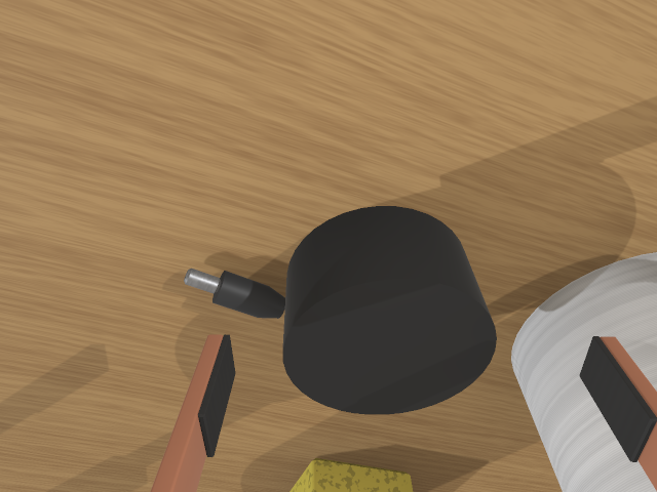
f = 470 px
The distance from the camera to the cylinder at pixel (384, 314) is 12.6 cm.
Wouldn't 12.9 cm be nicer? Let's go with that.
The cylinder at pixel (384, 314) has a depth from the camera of 12.6 cm.
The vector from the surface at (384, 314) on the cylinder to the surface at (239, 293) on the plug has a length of 5 cm.
